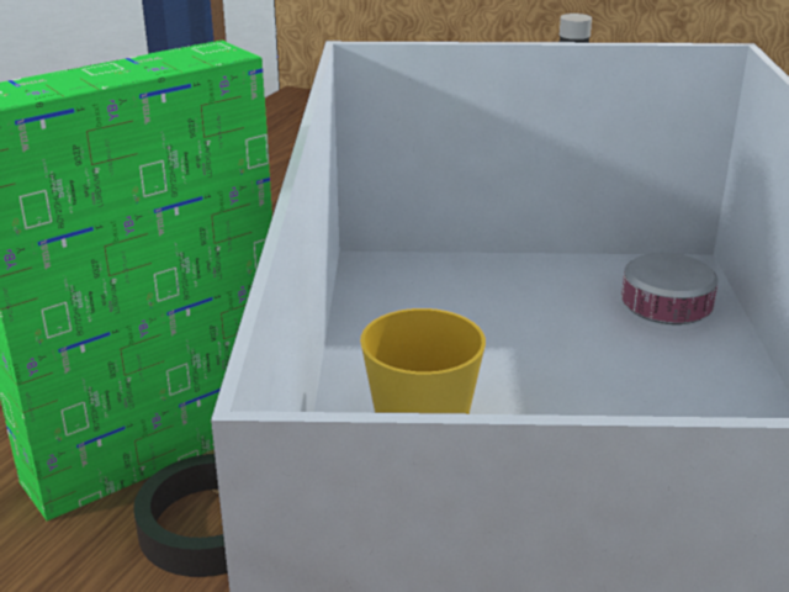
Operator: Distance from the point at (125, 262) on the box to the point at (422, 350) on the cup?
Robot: 24.2cm
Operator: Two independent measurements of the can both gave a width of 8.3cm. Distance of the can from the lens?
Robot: 92.3cm
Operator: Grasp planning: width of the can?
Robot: 8.3cm
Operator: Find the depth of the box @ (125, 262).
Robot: 66.7cm
